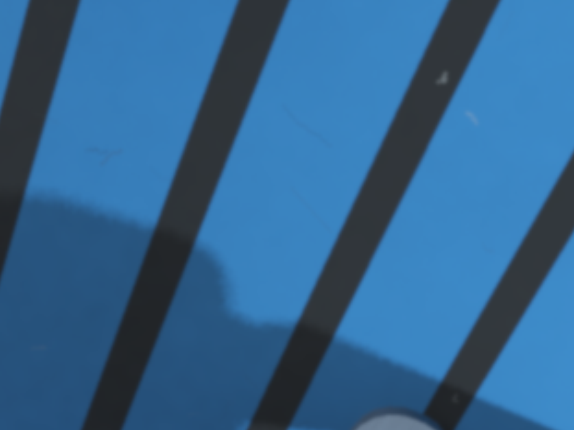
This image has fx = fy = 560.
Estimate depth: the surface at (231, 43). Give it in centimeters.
11.8 centimeters
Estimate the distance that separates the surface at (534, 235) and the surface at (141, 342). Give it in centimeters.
9.9 centimeters
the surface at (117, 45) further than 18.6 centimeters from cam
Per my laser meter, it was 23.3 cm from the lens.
Yes
